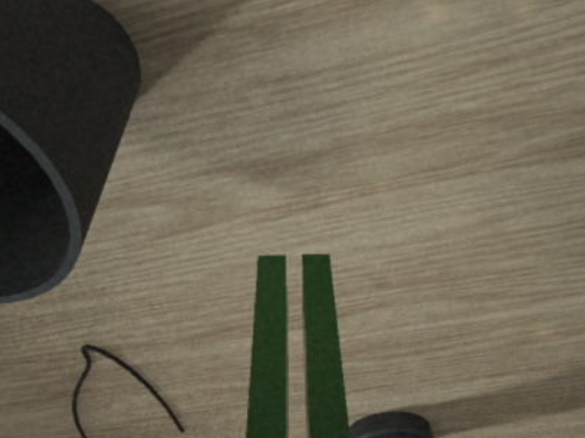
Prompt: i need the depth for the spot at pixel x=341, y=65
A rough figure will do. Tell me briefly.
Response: Looks like 20 centimeters.

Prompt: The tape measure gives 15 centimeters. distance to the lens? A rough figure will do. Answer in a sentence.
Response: You said it's 15 centimeters.

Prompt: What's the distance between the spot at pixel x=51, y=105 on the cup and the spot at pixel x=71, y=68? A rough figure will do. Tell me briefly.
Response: 2 centimeters

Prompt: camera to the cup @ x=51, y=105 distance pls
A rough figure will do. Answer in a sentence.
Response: That's 8 centimeters.

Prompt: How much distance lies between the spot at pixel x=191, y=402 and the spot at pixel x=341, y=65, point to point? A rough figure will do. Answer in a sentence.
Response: It comes to 26 centimeters.

